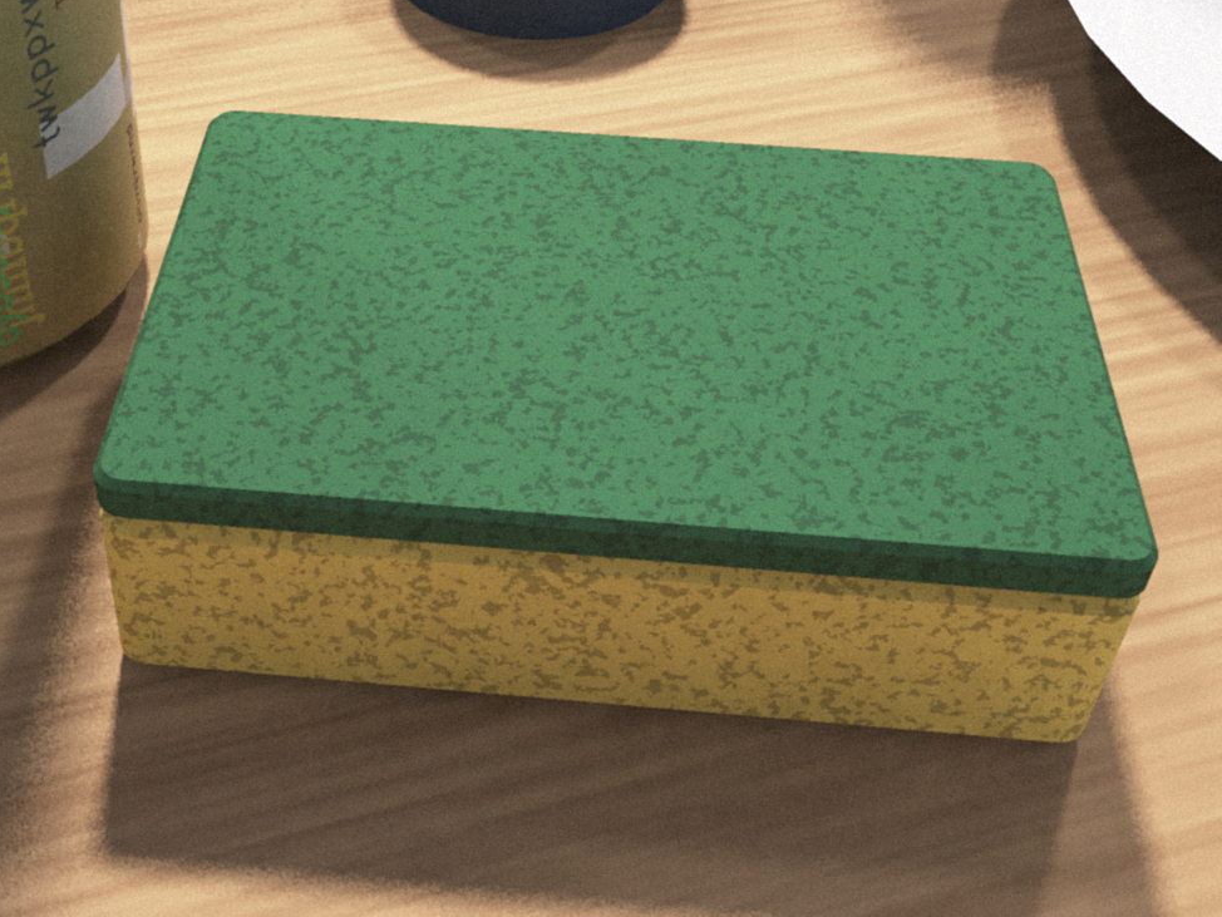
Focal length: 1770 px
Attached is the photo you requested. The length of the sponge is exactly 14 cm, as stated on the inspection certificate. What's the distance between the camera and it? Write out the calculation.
Physical span ≈ 14.0 cm (your figure)
Edges: (125, 372), (1131, 459)
Span in the image = √((1131 − 125)² + (459 − 372)²) = 1010 px
Distance = focal length × physical span ÷ span in the image = 1770 × 14.0 ÷ 1010 = 24.5 cm
